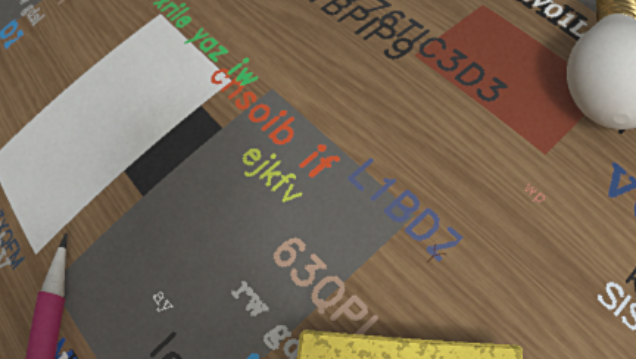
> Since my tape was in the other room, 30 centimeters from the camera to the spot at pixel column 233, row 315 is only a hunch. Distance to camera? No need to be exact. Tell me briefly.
The depth is 25 centimeters.
